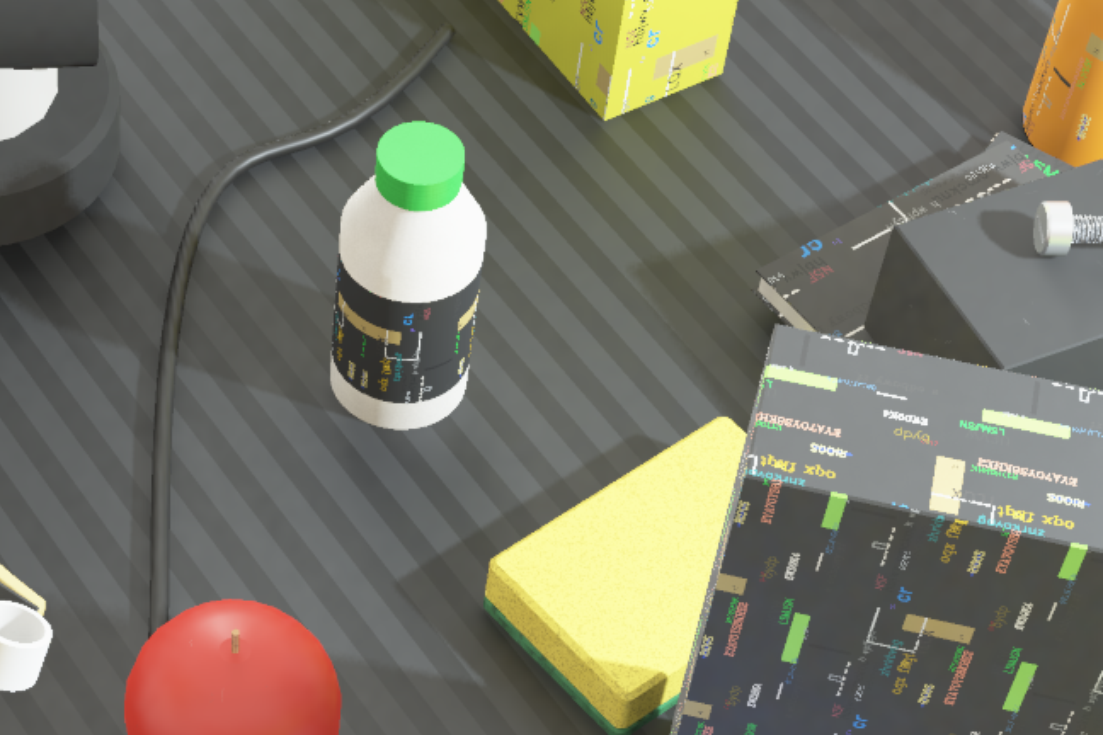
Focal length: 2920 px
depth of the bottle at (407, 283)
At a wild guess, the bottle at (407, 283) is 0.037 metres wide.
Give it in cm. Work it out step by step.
Real size ≈ 5.0 cm
Endpoints: (337, 269), (479, 281)
Apparent size = √((479 − 337)² + (281 − 269)²) = 143 px
Depth = focal length × real size ÷ apparent size = 2920 × 5.0 ÷ 143 = 102.1 cm
